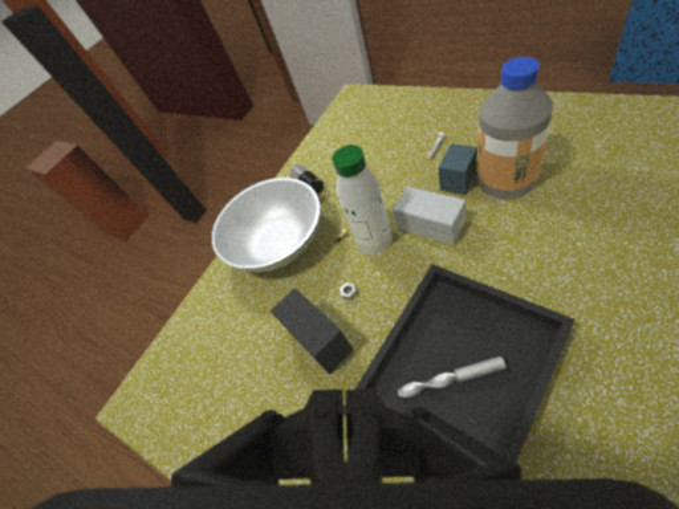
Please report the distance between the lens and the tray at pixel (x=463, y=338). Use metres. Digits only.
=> 0.35
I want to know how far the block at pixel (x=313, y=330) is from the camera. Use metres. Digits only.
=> 0.34
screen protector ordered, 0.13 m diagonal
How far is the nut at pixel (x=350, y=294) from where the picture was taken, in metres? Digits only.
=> 0.4
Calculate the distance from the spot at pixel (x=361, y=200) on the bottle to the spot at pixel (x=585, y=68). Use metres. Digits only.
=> 1.95
